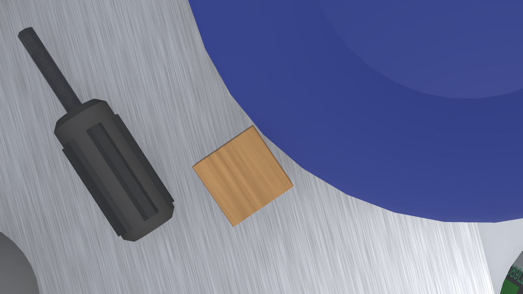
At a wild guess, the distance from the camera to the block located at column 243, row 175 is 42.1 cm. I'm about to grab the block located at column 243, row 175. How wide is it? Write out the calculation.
Distance ≈ 28.5 cm
Edges: (212, 196), (273, 155)
Apparent span = sqrt((273 - 212)^2 + (196 - 155)^2) = 73 px
Focal length ≈ 750 px
True span = distance * apparent span / focal length = 28.5 * 73 / 750 = 2.8 cm
